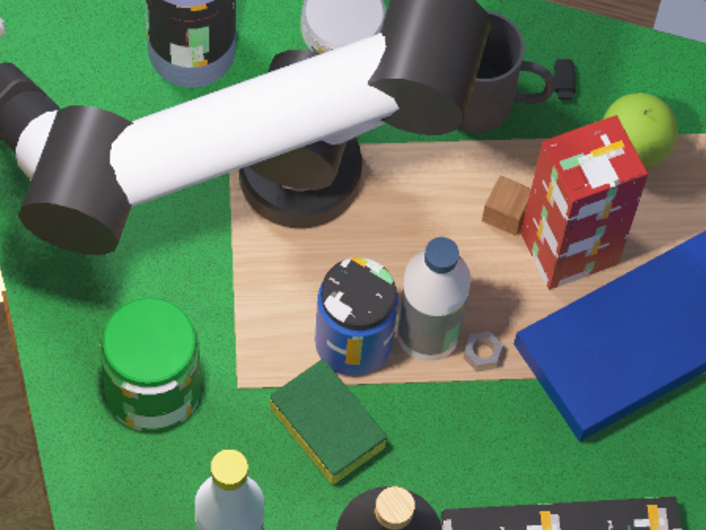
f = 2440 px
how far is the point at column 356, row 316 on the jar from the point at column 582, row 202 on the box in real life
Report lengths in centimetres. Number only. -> 23
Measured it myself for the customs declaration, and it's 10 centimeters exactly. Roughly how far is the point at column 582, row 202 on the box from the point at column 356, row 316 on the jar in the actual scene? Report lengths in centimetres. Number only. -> 10
